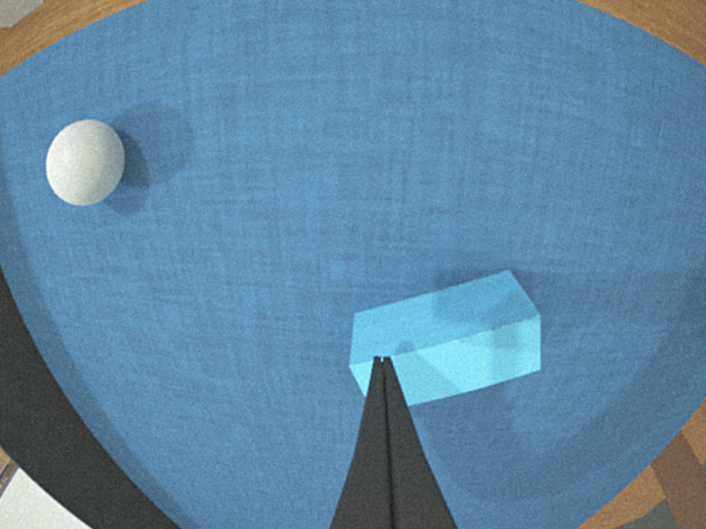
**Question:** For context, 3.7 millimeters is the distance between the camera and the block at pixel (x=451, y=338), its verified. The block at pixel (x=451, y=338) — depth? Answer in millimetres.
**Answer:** I think there's been a mix-up: it looks like 171 millimeters, not 3.7 millimeters.

